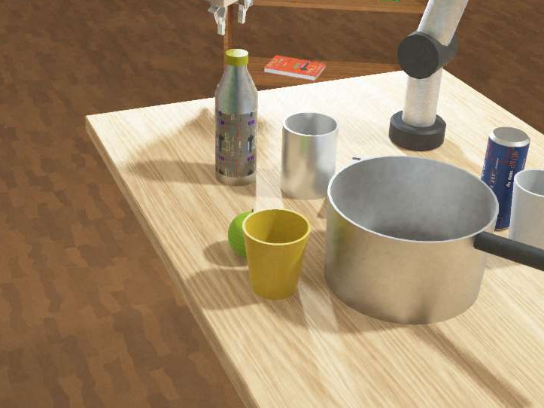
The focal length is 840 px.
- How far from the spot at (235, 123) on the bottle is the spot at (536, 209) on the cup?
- 41.7 centimetres.
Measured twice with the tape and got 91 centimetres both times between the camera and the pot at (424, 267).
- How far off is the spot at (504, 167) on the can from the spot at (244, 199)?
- 35.7 centimetres.
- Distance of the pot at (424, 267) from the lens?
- 91 centimetres.
